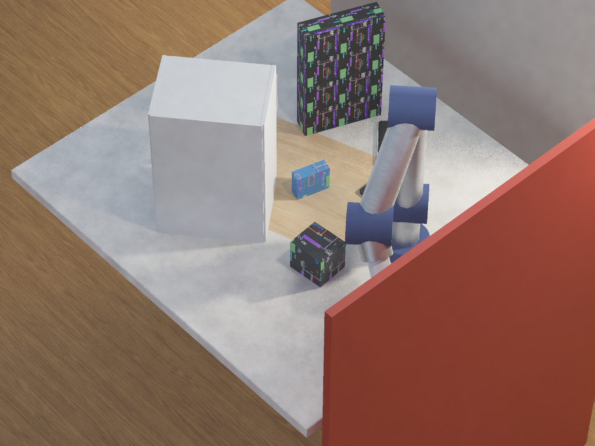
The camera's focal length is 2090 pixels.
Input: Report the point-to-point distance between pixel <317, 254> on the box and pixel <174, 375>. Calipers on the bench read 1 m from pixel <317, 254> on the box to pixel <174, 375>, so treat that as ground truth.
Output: 1 m.
